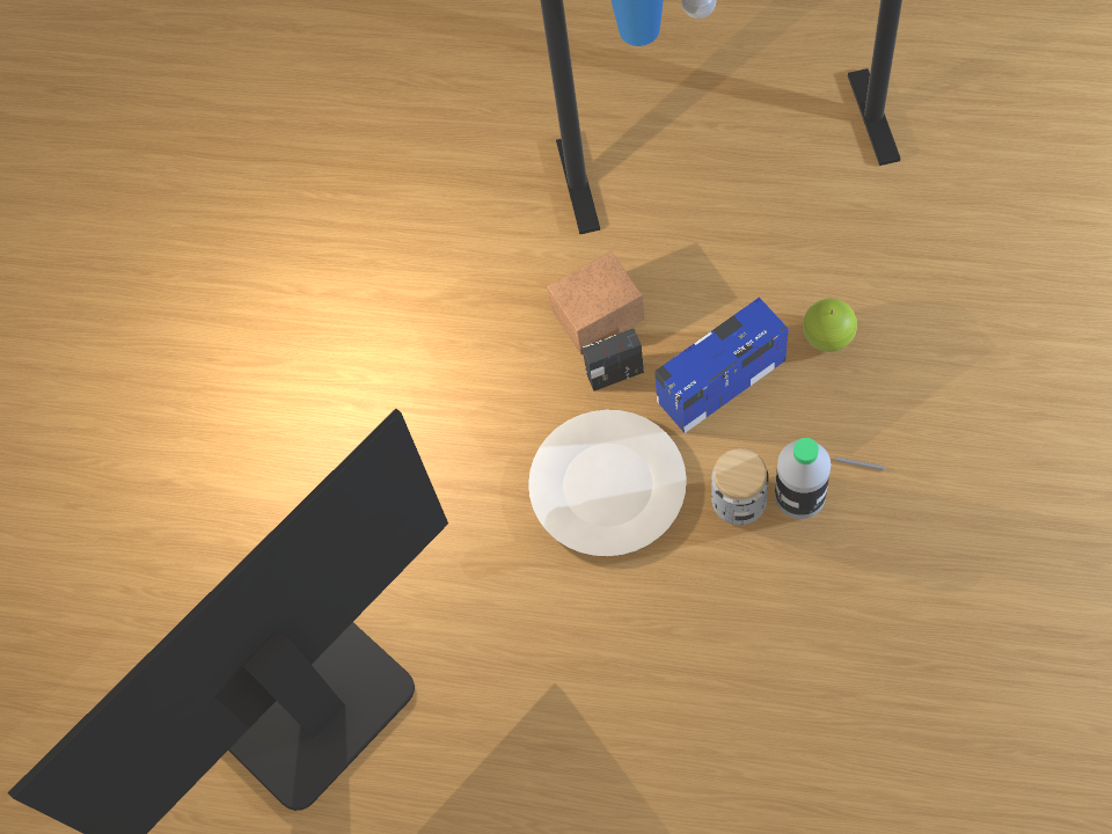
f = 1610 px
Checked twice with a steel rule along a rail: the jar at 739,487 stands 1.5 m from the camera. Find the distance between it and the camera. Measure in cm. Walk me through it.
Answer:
Depth ≈ 150.0 cm (your figure)
So the depth is 150.0 cm.
